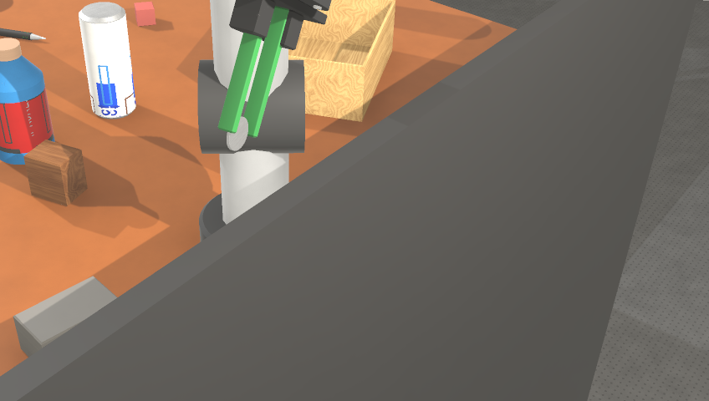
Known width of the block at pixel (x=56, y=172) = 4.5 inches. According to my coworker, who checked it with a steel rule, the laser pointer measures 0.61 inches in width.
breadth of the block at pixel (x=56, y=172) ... 4.5 inches
